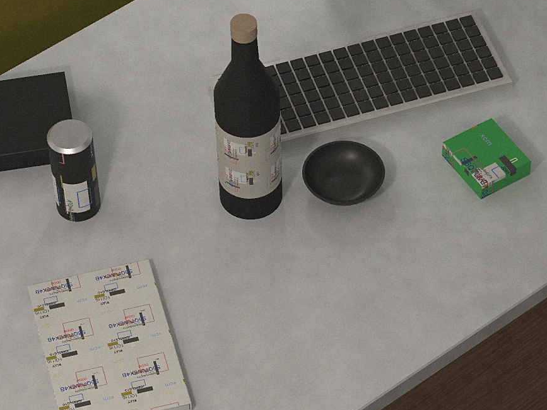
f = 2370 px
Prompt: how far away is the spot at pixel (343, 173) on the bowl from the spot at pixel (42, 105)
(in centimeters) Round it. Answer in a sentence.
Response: That's roughly 38 centimeters.

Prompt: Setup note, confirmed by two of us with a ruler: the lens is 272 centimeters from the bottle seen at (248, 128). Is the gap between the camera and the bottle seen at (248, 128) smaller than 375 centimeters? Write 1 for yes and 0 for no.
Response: 1

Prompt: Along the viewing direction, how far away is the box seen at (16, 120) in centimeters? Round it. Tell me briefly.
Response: Depth: 292 centimeters.

